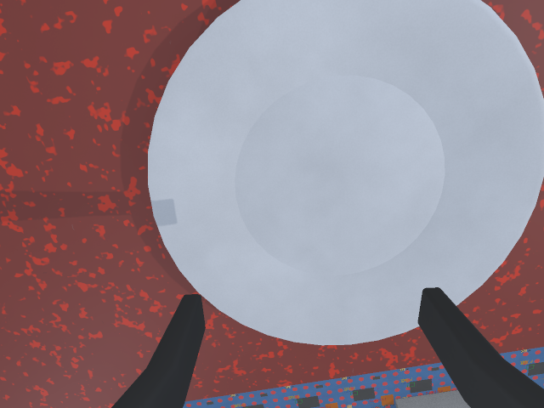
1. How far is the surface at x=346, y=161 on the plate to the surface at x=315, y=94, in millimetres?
About 44 millimetres.
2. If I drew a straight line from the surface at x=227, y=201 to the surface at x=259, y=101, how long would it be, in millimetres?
roughly 64 millimetres
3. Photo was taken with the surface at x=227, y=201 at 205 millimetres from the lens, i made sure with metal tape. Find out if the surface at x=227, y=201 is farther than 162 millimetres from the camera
Yes
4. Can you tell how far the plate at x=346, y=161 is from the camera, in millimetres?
It's 197 millimetres away.
